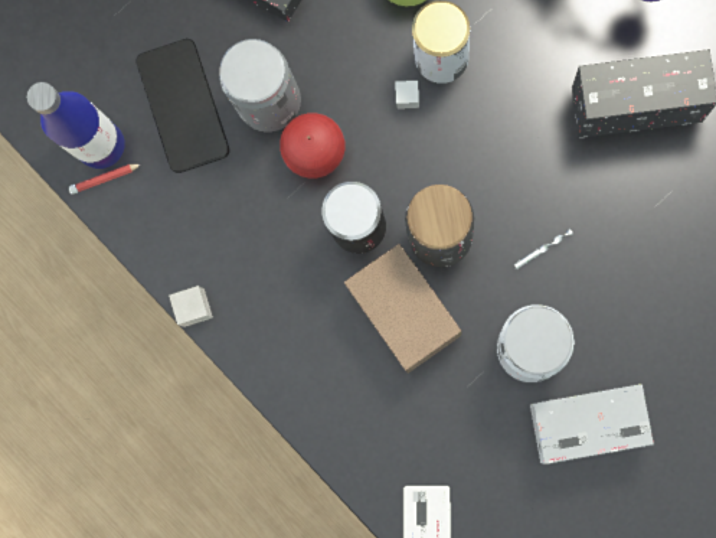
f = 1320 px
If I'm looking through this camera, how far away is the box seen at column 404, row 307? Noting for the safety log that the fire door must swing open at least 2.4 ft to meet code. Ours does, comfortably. 5 ft
